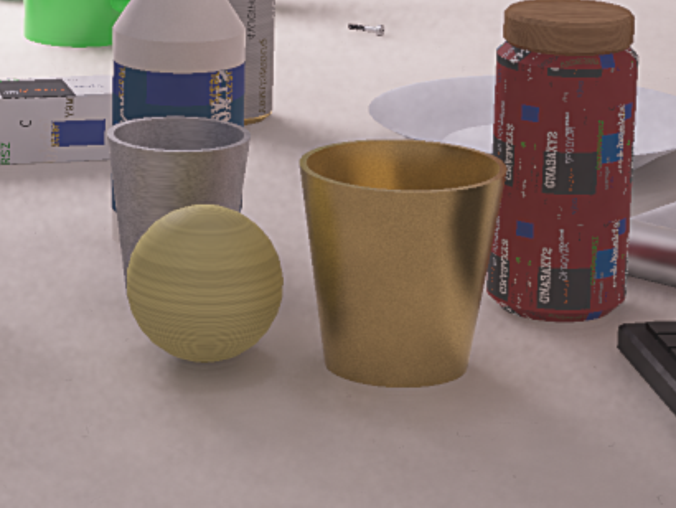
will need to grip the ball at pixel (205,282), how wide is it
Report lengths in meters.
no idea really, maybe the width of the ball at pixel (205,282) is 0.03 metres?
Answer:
It's about 0.07 metres across.
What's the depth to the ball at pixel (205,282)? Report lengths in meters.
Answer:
The depth is 1.25 metres.
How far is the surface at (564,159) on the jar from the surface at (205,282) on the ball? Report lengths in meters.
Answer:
About 0.18 metres apart.
